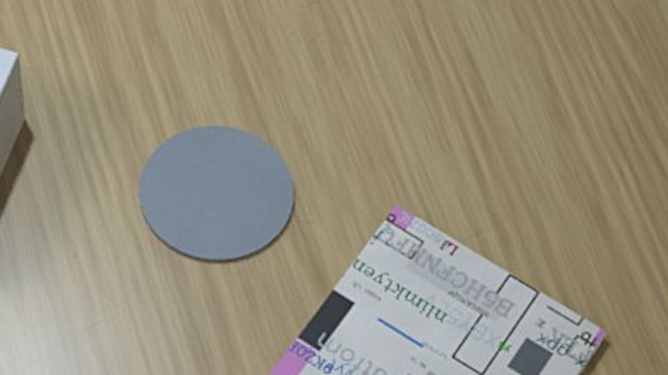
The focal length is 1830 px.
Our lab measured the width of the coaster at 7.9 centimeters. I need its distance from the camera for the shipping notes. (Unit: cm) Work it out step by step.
Physical size = 7.9 cm (from the question)
Edges: (139, 193), (293, 193)
Size in the image = 293 - 139 = 154 px
Distance from the camera = focal length * physical size / size in the image = 1830 * 7.9 / 154 = 93.9 cm
